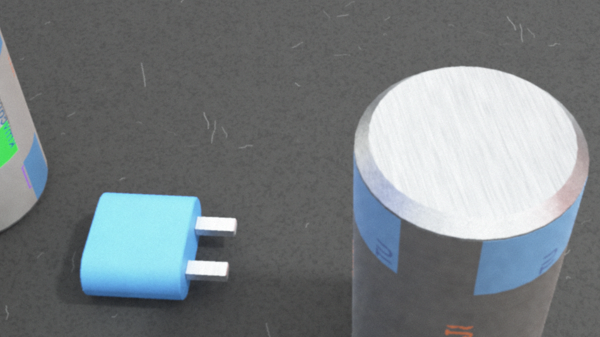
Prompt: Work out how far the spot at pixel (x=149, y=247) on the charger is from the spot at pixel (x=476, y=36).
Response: My estimate is 20.6 centimeters.

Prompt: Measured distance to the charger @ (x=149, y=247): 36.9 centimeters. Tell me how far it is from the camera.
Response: 36.9 centimeters, going by the figure you gave.

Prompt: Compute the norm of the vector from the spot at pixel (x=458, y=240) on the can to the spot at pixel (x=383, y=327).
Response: I get 6.1 centimeters.

